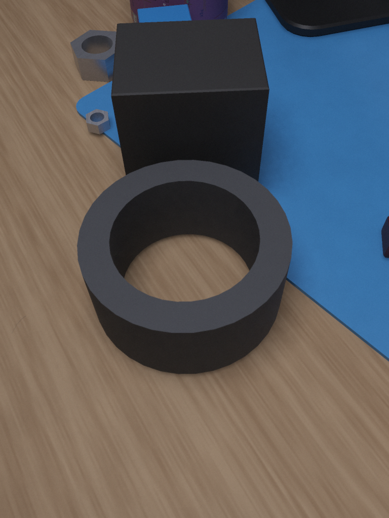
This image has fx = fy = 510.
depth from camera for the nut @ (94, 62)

0.4 m

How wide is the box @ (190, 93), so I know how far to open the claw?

0.08 m

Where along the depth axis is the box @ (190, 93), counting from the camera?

0.26 m

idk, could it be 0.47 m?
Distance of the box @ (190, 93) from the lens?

0.26 m

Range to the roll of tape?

0.3 m

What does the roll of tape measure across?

0.11 m

